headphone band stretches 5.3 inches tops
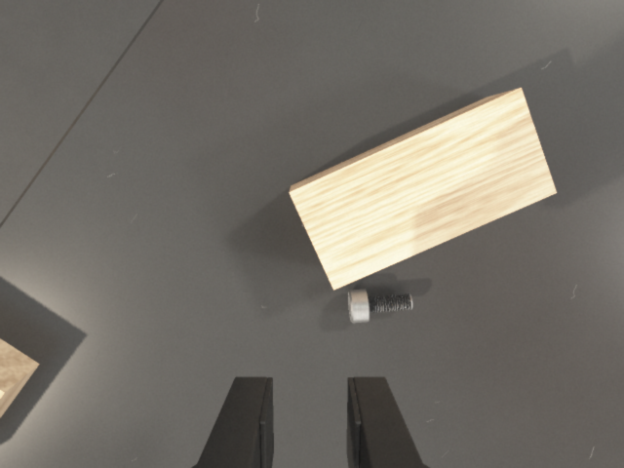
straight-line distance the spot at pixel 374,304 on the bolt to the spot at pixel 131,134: 5.3 inches
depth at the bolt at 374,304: 8 inches
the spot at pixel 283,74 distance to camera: 7.6 inches
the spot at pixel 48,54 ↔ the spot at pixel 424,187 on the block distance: 32.7 inches
